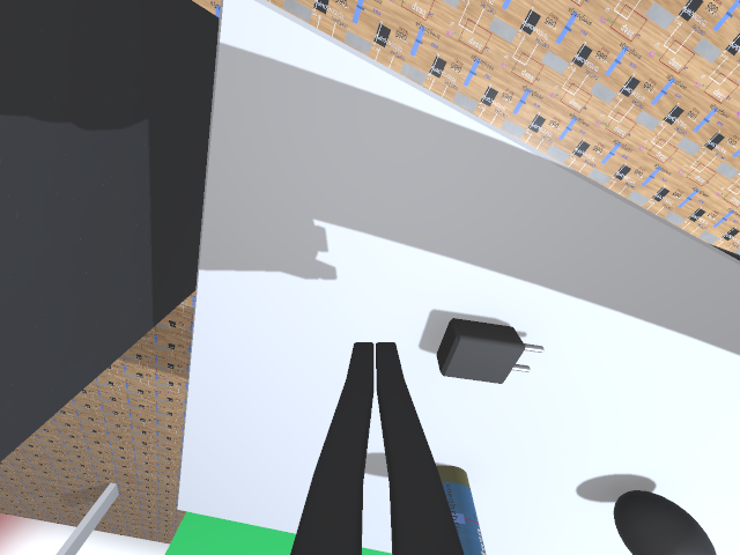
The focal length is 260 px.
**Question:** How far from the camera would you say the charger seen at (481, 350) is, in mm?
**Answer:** 154 mm

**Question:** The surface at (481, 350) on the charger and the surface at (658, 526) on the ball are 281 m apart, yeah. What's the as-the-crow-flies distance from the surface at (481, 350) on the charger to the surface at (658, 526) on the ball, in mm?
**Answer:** It looks closer to 281 mm, so I'd double-check that 281 m.

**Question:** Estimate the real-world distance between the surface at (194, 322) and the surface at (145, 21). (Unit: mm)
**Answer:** 396 mm

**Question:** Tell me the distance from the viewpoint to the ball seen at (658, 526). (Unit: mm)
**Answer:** 235 mm

